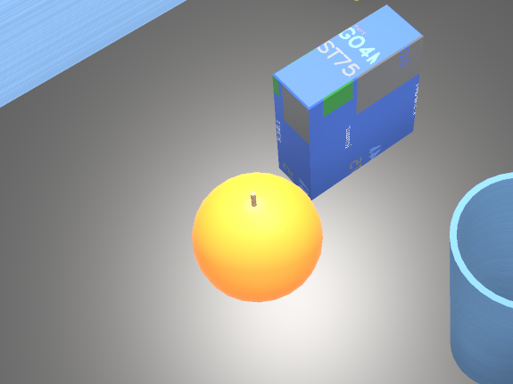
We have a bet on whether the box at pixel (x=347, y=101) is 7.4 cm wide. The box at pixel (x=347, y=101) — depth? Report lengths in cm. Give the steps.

Physical size ≈ 9.5 cm
Endpoints: (277, 147), (422, 48)
Apparent size = sqrt((422 - 277)^2 + (147 - 48)^2) = 176 px
Focal length ≈ 1040 px
Depth = focal length * physical size / apparent size = 1040 * 9.5 / 176 = 56.1 cm
